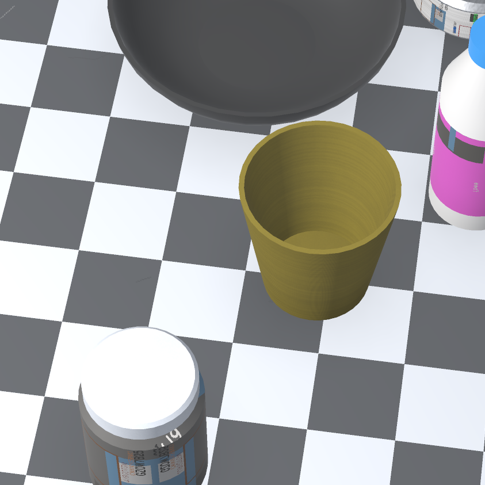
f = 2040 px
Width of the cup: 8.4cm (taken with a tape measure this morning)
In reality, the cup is 8.4cm wide.
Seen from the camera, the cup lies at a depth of 118.4cm.
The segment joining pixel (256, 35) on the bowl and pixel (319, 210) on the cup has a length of 14.9cm.
